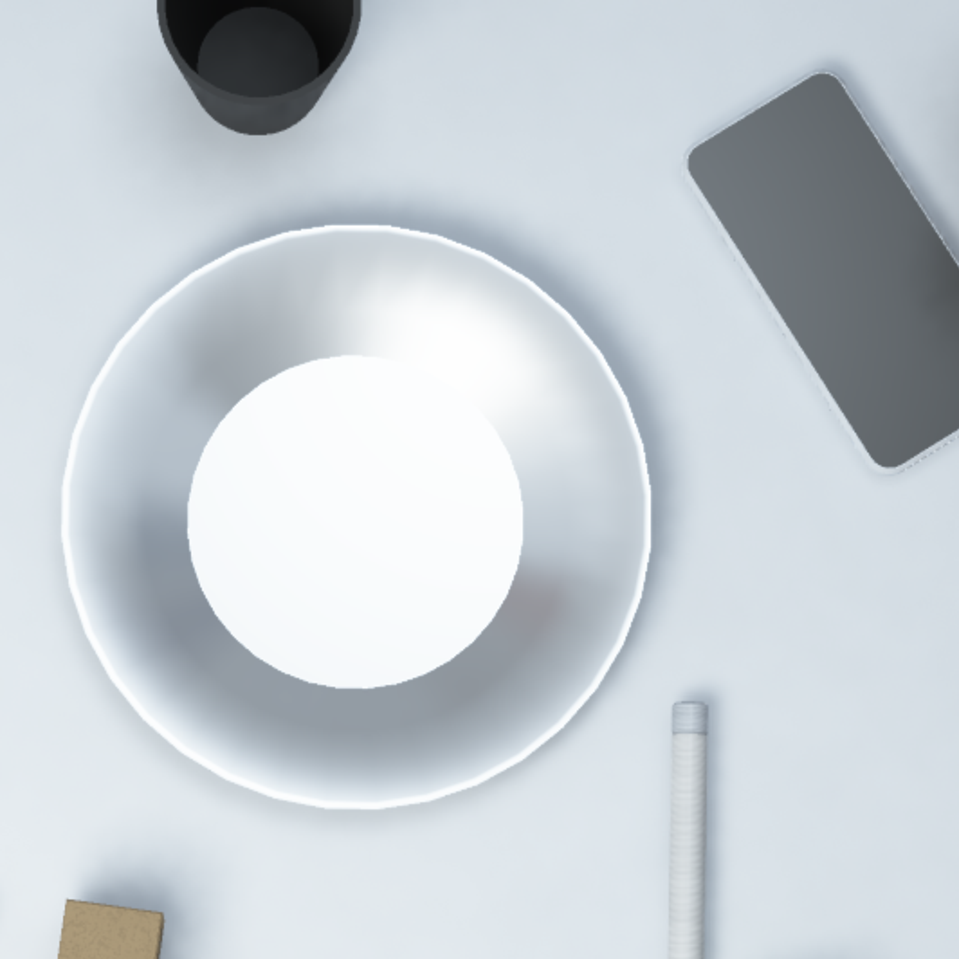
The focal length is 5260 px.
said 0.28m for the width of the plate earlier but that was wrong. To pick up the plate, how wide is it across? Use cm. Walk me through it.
Distance from the camera ~ 199.1 cm
Edge pixels: (62, 517), (649, 517)
Size in the image = 649 - 62 = 587 px
Actual size = distance from the camera * size in the image / focal length = 199.1 * 587 / 5260 = 22.2 cm
